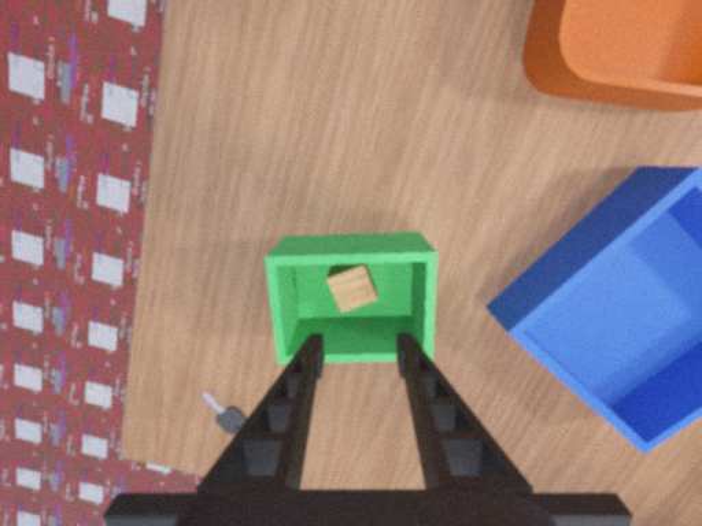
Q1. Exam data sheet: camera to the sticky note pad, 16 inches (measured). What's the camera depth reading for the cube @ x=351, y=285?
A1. 8.8 inches

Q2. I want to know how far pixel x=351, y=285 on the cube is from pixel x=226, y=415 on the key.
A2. 7 inches

